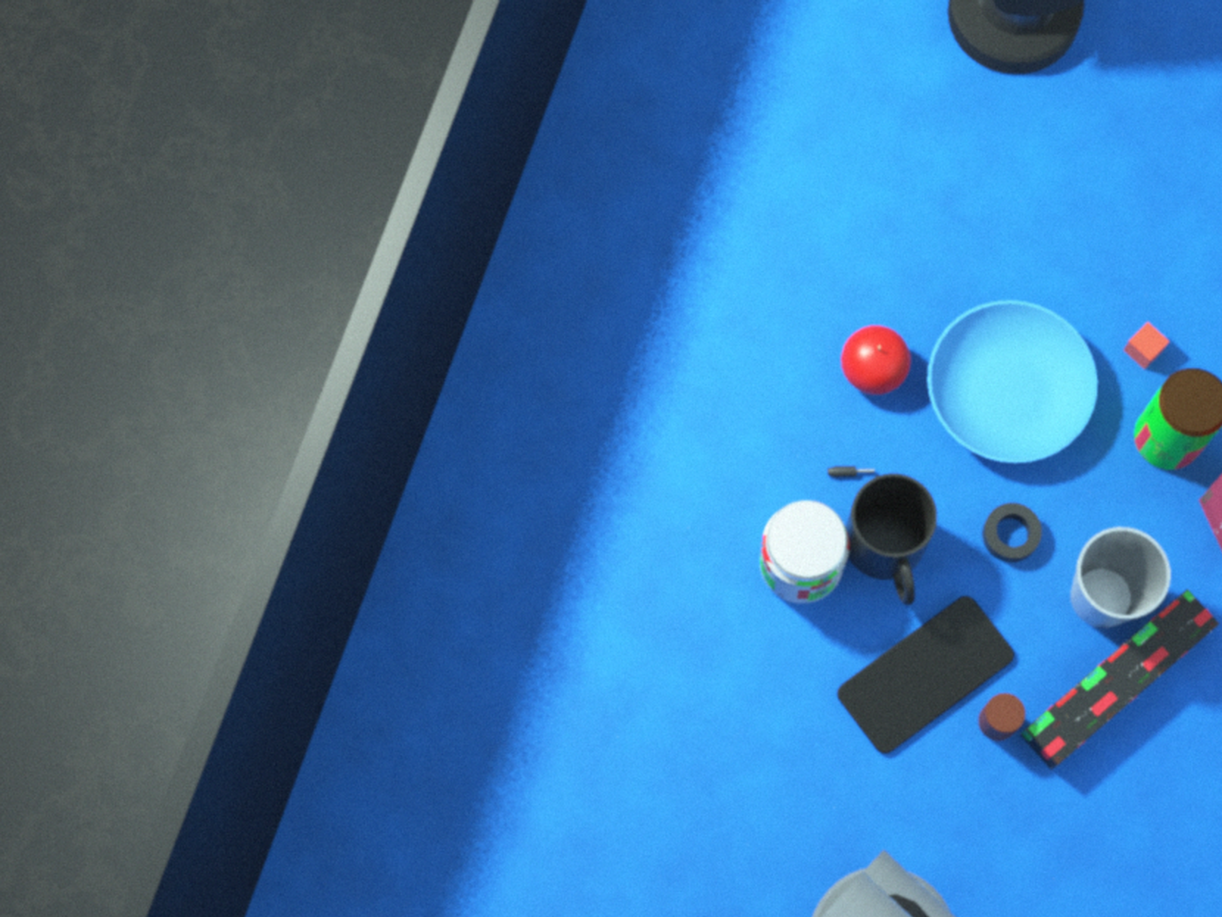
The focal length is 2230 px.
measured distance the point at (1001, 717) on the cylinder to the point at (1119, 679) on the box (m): 0.12
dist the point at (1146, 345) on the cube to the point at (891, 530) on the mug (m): 0.3
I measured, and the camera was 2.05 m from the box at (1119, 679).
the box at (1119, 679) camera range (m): 2.05
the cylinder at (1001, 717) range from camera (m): 2.02
